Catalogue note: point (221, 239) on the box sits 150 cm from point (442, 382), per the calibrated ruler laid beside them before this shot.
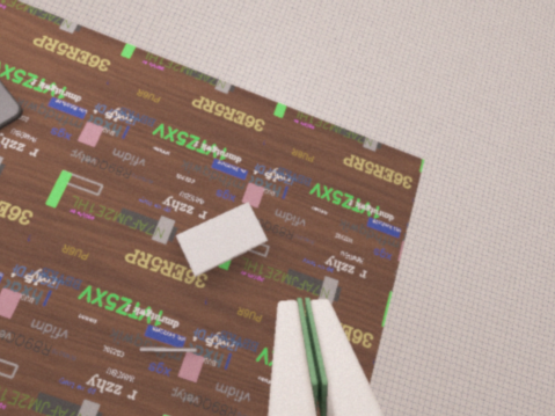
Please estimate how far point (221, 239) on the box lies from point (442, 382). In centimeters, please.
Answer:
Straight line: 150 cm.
